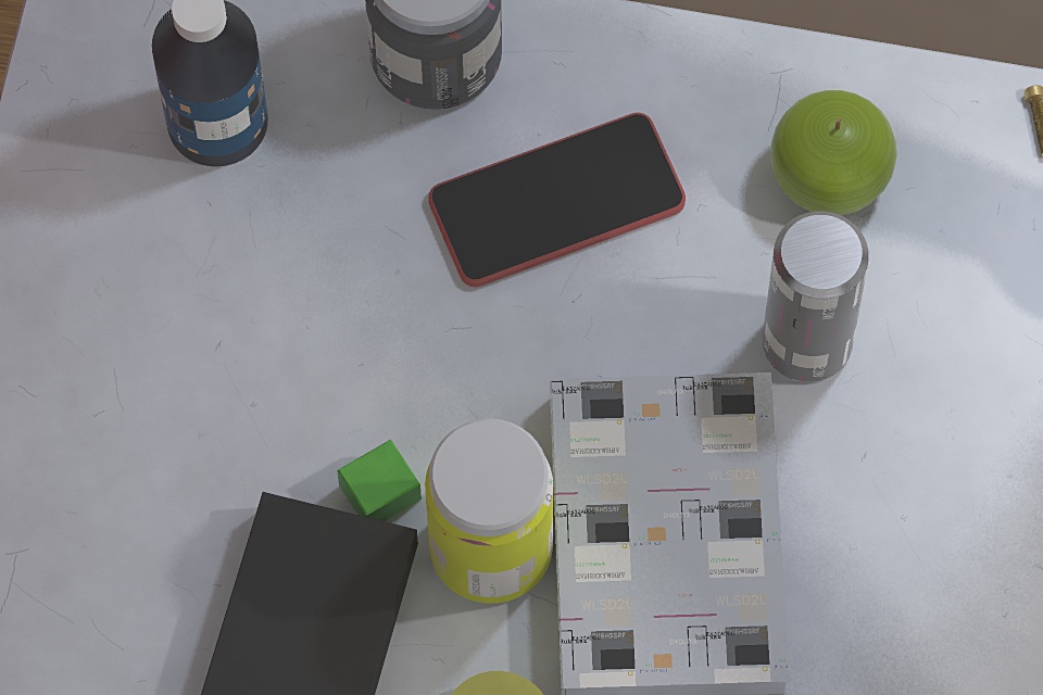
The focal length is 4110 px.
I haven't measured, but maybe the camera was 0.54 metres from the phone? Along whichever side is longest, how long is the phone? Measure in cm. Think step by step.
Depth: about 243.6 cm
Edges: (444, 240), (669, 158)
Apparent span = sqrt((669 - 444)^2 + (240 - 158)^2) = 239 px
Actual span = depth * apparent span / focal length = 243.6 * 239 / 4110 = 14.2 cm
